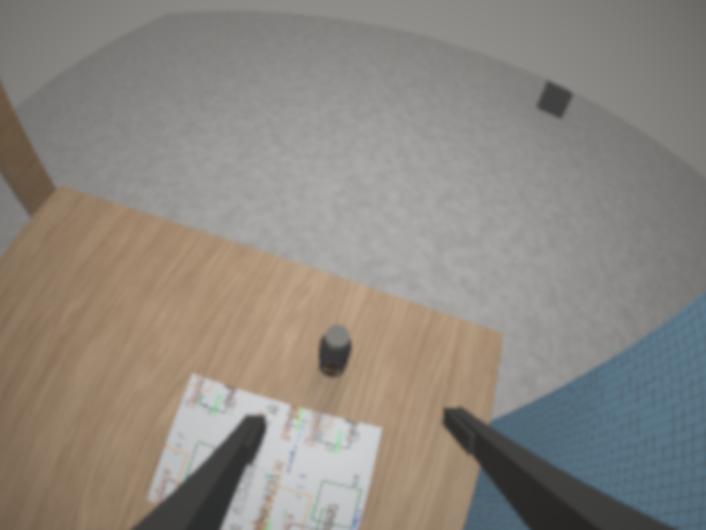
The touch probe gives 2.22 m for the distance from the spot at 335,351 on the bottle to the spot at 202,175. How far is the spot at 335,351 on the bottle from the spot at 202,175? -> 2.22 m.
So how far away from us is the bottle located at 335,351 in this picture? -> 0.562 m.
